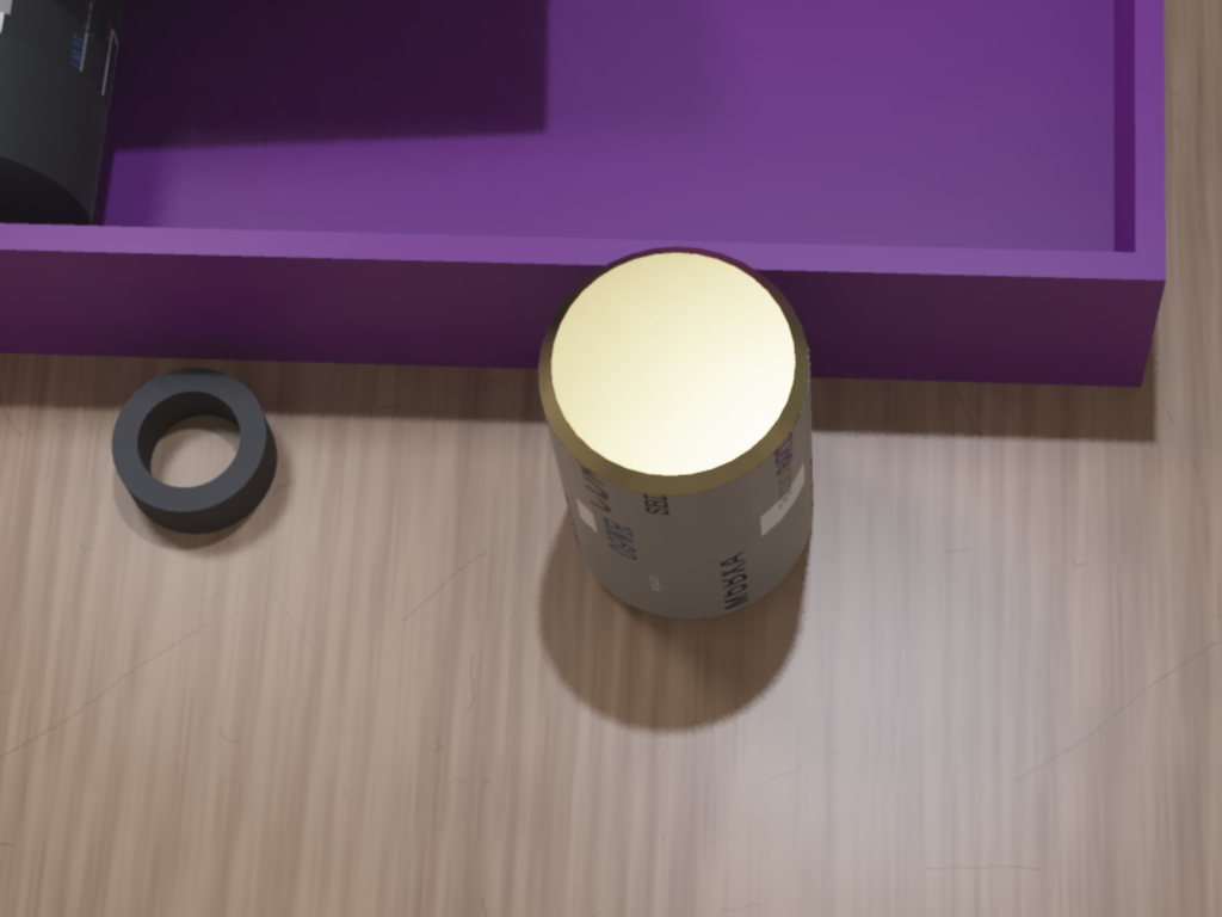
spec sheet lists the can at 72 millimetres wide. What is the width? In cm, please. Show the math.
Real size = 7.2 cm (from the question)
Answer: 7.2 cm
